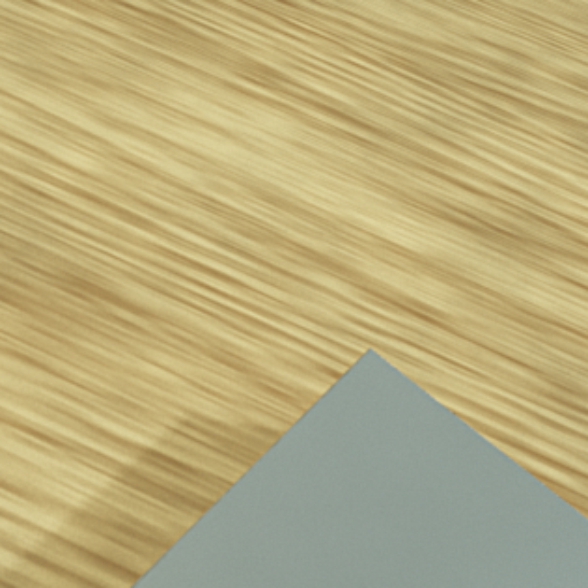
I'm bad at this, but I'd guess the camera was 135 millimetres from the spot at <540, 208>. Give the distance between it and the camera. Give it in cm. 32 cm
